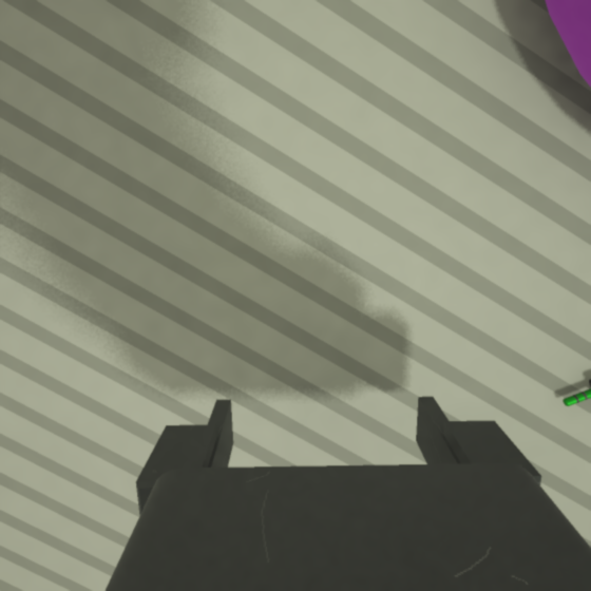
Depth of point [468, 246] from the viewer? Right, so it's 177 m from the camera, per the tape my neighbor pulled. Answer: I think there's been a mix-up: it looks like 177 mm, not 177 m.
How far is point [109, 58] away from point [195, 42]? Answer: Around 33 mm, point to point.
